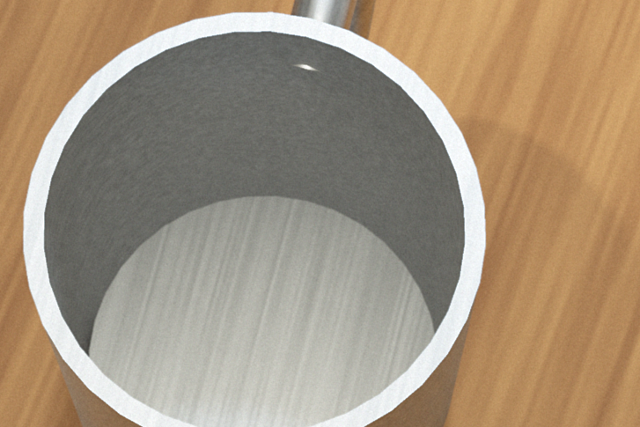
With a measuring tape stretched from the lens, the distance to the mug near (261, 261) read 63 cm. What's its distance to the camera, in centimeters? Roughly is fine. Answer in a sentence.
The mug near (261, 261) sits 63 cm from the camera.
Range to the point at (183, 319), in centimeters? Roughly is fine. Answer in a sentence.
The scene depth at the point at (183, 319) is 63 cm.
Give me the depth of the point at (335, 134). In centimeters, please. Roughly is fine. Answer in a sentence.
Seen from the camera, the point at (335, 134) lies at a depth of 58 cm.
